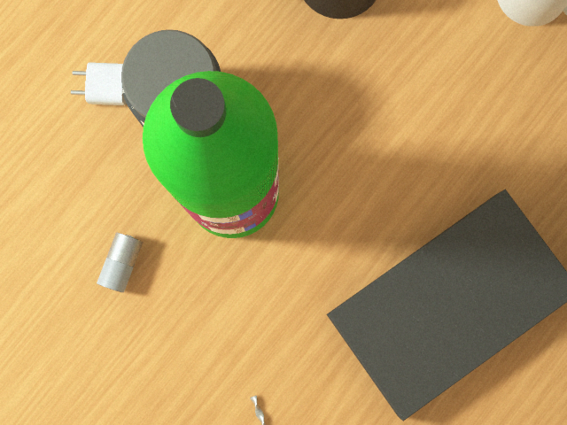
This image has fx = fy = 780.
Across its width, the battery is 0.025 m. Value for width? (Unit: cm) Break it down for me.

True span = 2.5 cm (given)
There's nothing to calculate: the width is 2.5 cm.
